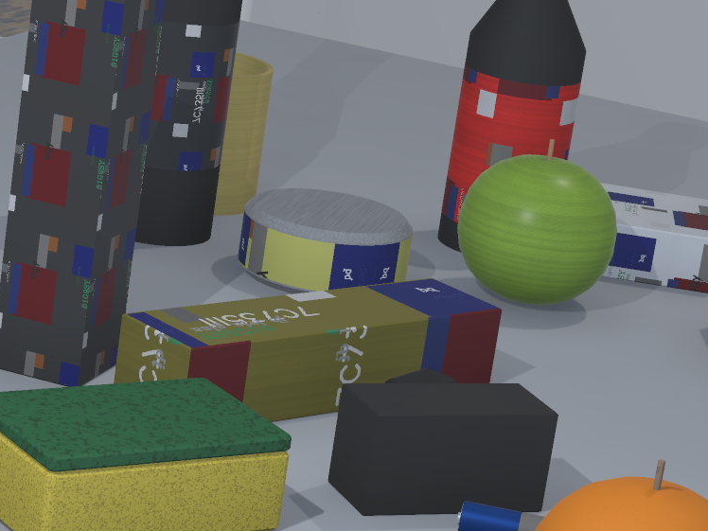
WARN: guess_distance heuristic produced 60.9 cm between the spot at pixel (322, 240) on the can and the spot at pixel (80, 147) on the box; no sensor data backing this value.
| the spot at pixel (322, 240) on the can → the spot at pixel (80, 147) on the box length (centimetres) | 21.9 |
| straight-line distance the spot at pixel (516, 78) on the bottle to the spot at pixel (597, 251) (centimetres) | 12.1 |
